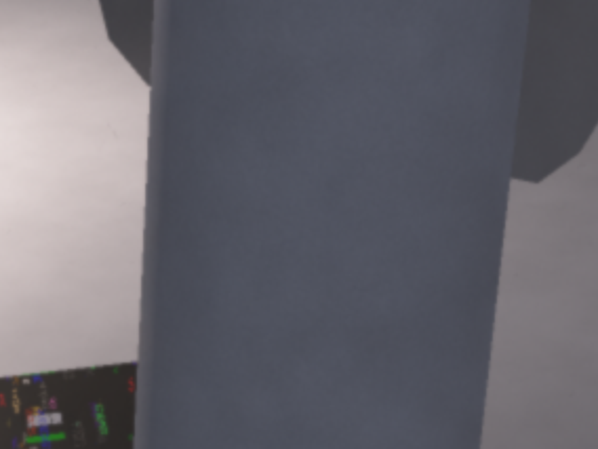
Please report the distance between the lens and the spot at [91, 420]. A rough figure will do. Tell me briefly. The spot at [91, 420] sits 28 inches from the camera.
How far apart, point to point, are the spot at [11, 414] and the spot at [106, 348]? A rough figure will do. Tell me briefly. The Euclidean distance from the spot at [11, 414] to the spot at [106, 348] measures 5 inches.
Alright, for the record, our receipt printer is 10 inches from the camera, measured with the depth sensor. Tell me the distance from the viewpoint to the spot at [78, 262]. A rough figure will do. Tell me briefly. Seen from the camera, the spot at [78, 262] lies at a depth of 36 inches.
